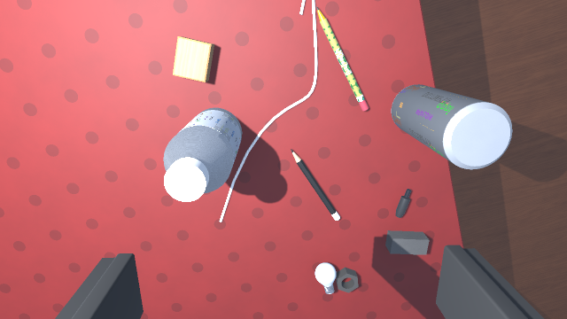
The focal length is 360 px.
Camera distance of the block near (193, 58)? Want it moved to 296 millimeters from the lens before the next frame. roughly 351 millimeters
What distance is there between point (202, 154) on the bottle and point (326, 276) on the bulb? roughly 244 millimeters
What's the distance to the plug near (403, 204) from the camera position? roughly 421 millimeters
